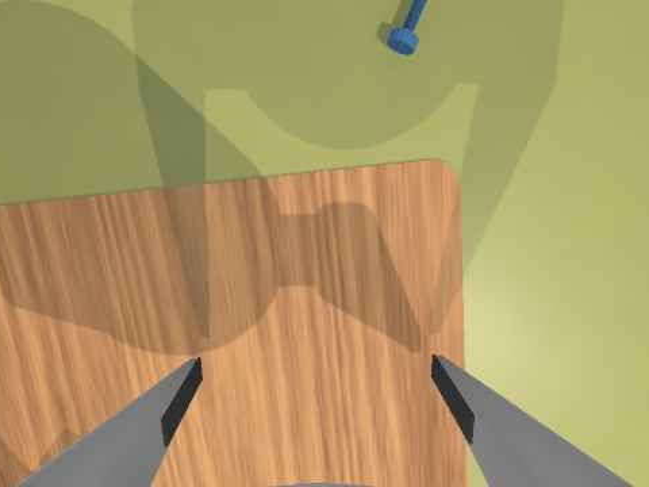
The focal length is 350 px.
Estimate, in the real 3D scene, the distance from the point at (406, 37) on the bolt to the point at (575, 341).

13.2 centimeters.

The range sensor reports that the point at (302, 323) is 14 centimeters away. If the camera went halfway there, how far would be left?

7 centimeters.

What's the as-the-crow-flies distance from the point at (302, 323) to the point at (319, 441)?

5.5 centimeters.

